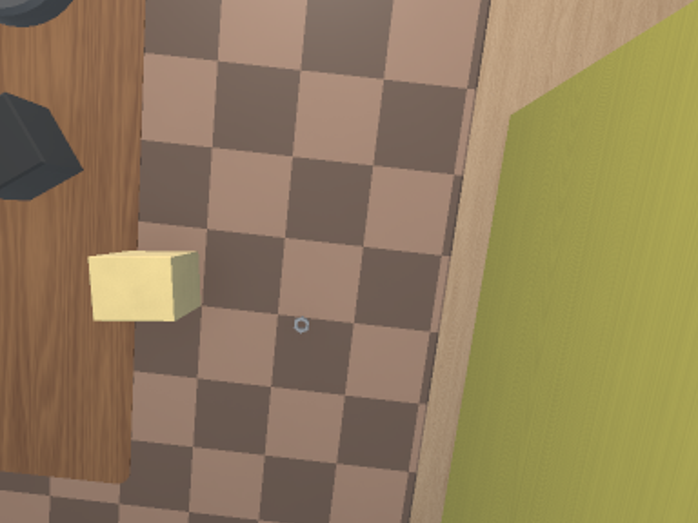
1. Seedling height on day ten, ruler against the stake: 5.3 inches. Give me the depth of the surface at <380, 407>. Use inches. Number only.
13.1
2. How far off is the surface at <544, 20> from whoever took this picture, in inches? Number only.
38.8
